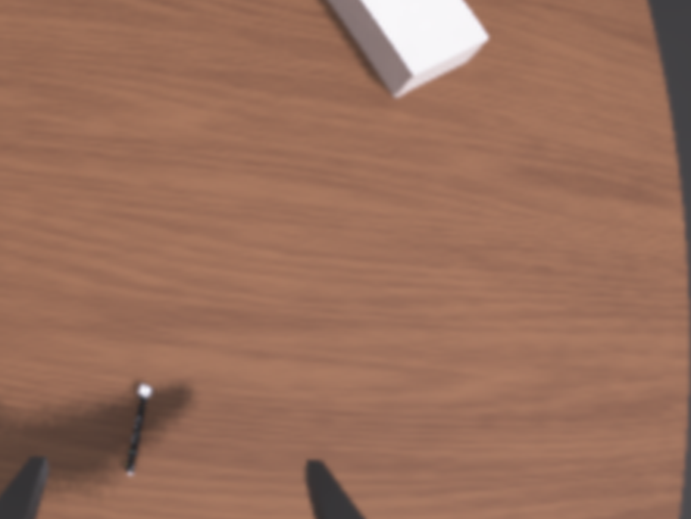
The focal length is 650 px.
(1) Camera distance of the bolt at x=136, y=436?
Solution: 0.182 m
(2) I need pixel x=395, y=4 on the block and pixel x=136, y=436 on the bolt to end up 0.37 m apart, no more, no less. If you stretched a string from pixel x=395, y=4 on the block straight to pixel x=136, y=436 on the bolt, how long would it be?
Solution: 0.168 m
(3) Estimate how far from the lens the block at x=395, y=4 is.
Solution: 0.218 m
